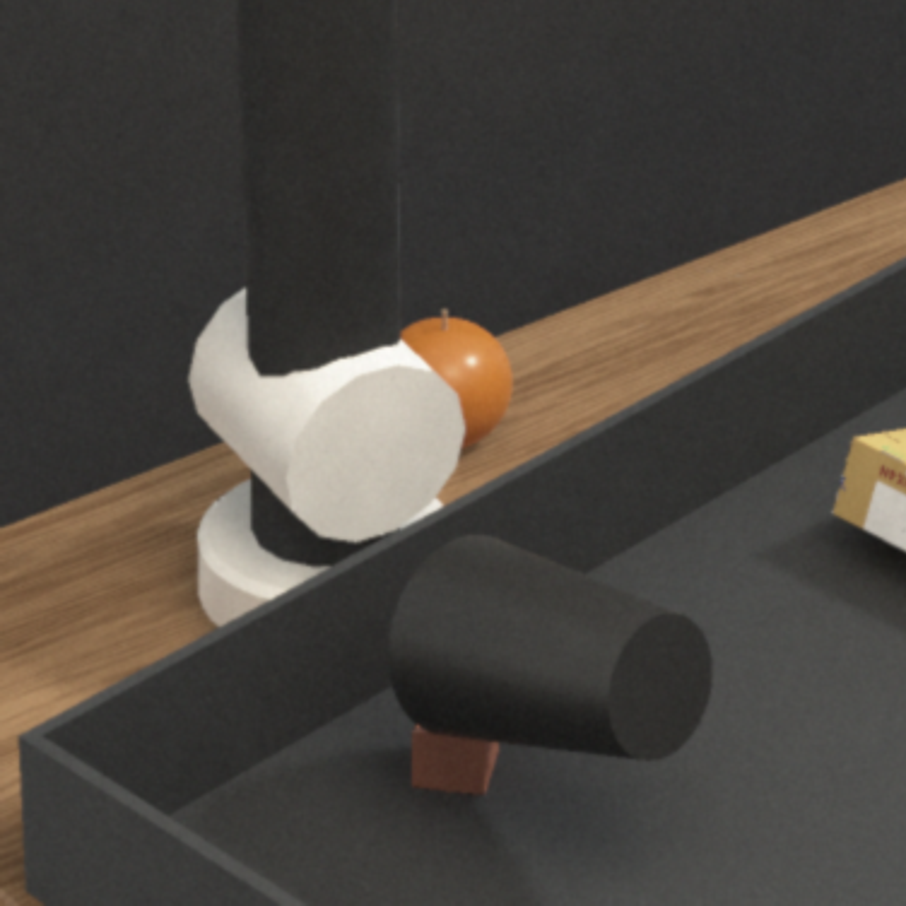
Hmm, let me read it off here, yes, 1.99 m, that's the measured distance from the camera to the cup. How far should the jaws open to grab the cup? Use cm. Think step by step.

Depth = 199.0 cm, as given
Edges: (539, 745), (562, 566)
Apparent span = √((562 - 539)² + (745 - 566)²) = 180 px
Focal length ≈ 3760 px
True span = depth × apparent span / focal length = 199.0 × 180 / 3760 = 9.5 cm
